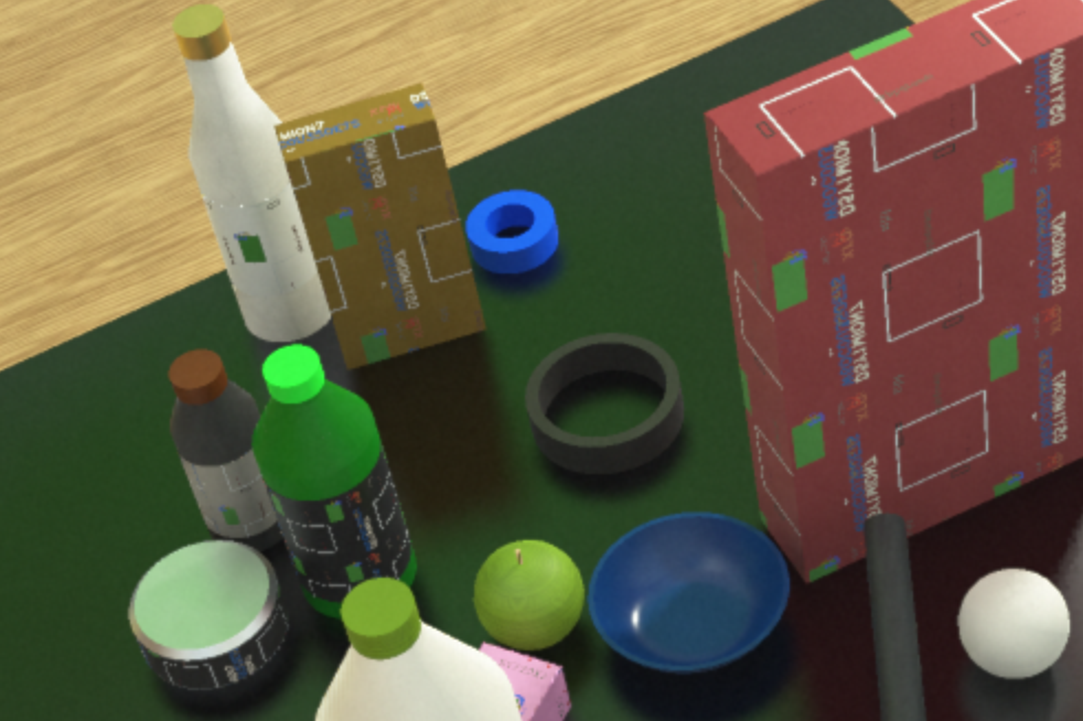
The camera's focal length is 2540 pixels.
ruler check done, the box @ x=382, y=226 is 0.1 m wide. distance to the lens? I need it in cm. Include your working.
Actual size ≈ 10.0 cm (from the question)
Opposite edges: (311, 247), (455, 205)
Apparent size = √((455 - 311)² + (247 - 205)²) = 150 px
Distance = focal length × actual size / apparent size = 2540 × 10.0 / 150 = 169.3 cm
